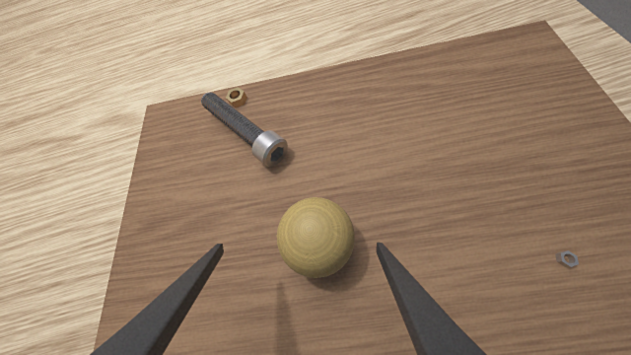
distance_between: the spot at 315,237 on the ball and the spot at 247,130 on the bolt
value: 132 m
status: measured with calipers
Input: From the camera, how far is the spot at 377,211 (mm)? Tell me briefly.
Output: That's 198 mm.
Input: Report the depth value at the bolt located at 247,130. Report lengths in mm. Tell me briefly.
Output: Approximately 222 mm.
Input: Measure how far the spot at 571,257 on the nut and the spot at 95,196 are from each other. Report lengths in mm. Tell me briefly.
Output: Approximately 429 mm.
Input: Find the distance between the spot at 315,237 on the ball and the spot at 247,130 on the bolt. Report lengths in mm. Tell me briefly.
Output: That 132 m doesn't fit this picture. I'd estimate 132 mm.
